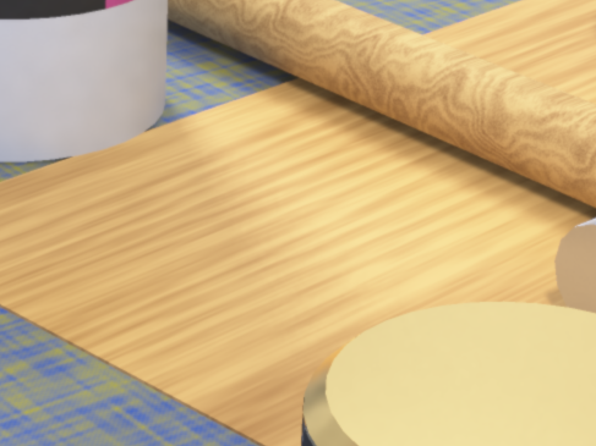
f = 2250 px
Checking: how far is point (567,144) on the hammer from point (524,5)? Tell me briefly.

approx 159 mm

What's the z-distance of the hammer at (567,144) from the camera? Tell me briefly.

The depth is 571 mm.

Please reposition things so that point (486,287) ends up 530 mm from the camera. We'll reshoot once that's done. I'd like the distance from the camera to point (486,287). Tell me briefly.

Somewhere near 538 mm.

